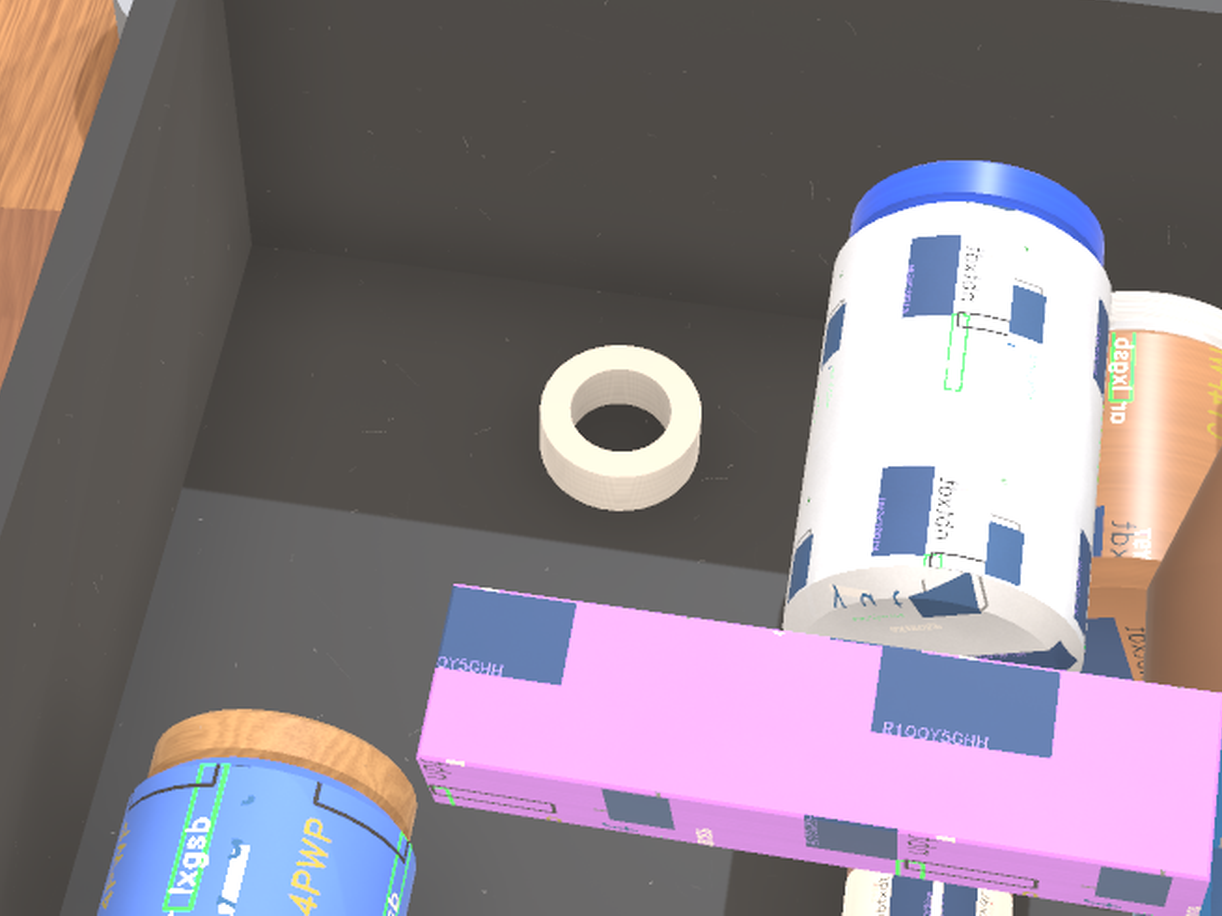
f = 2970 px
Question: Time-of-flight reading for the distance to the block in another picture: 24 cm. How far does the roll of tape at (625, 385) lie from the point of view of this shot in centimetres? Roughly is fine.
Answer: 96 cm

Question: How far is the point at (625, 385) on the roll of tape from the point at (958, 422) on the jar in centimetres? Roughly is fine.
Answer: 19 cm

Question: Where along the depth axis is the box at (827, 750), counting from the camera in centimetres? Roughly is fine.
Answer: 72 cm

